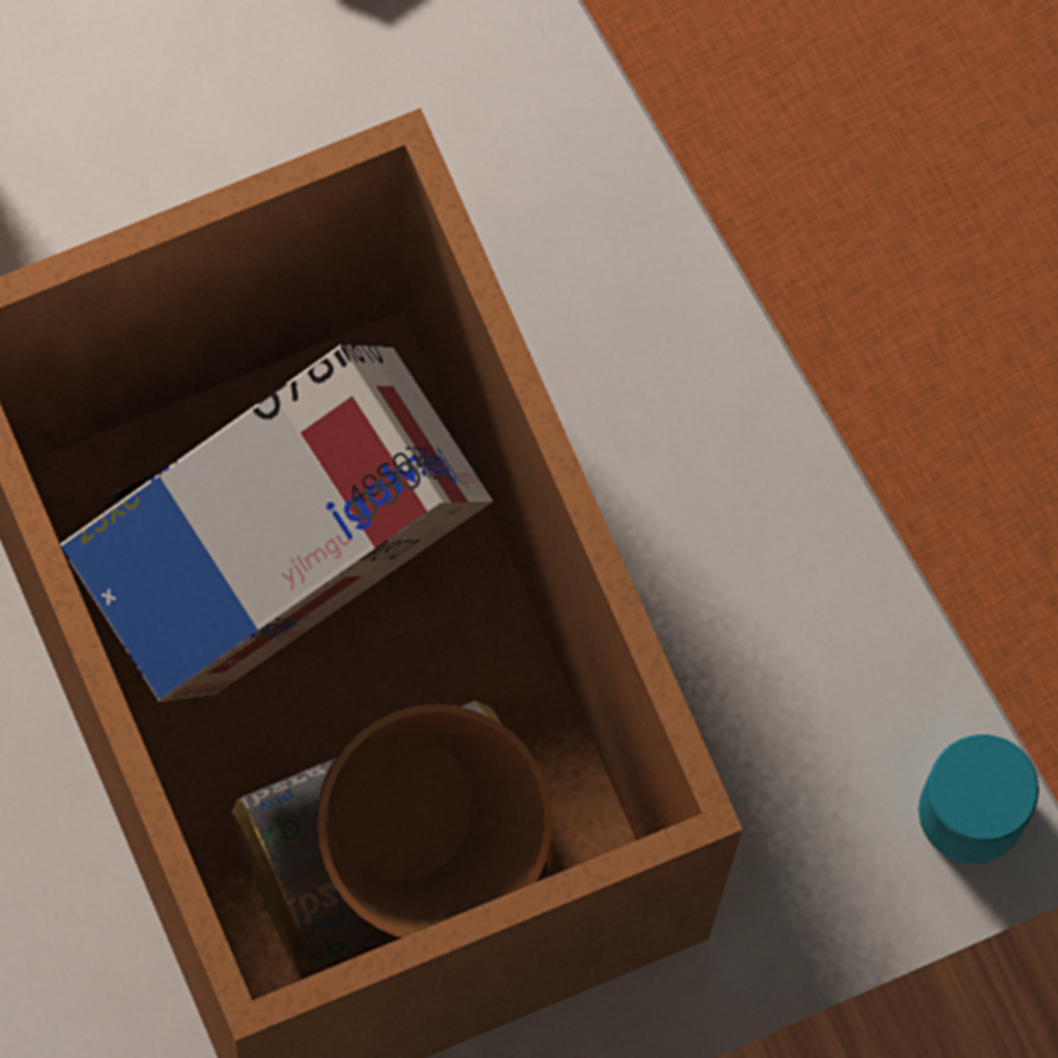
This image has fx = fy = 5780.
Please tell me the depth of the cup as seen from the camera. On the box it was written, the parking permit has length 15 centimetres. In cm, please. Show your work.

Real size ≈ 9.0 cm
Opposite edges: (323, 856), (539, 766)
Apparent size = √((539 - 323)² + (856 - 766)²) = 234 px
Depth = focal length × real size / apparent size = 5780 × 9.0 / 234 = 222.3 cm
